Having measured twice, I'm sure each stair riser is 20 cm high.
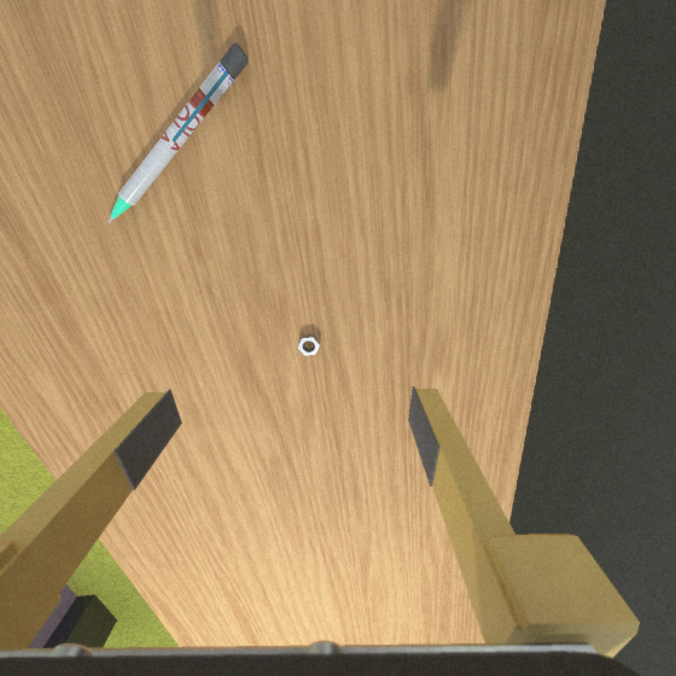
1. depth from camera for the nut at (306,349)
23.9 cm
